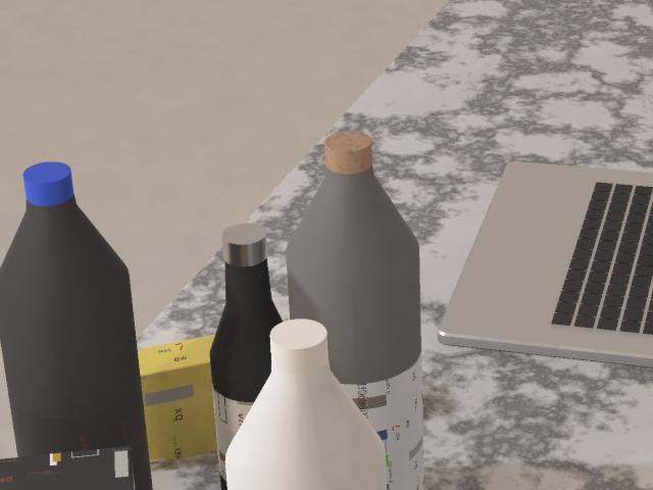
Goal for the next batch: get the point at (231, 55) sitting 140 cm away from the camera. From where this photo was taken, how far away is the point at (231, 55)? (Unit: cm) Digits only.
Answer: 422
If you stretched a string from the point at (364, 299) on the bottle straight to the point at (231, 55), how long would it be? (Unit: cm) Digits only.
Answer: 310
